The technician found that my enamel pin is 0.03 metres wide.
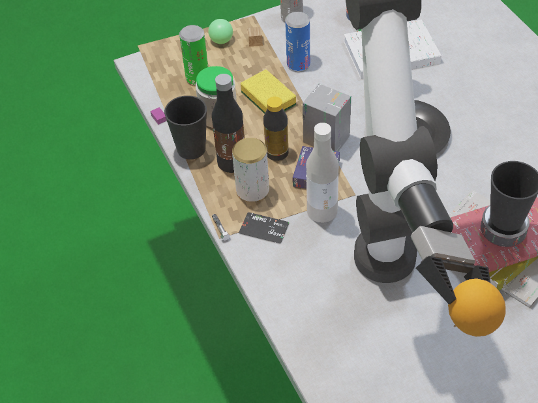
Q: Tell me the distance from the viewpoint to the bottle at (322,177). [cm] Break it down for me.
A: True size ≈ 5.7 cm
Opposite edges: (306, 172), (338, 172)
Apparent size = 338 - 306 = 32 px
Focal length ≈ 930 px
Depth = focal length × true size / apparent size = 930 × 5.7 / 32 = 165.7 cm
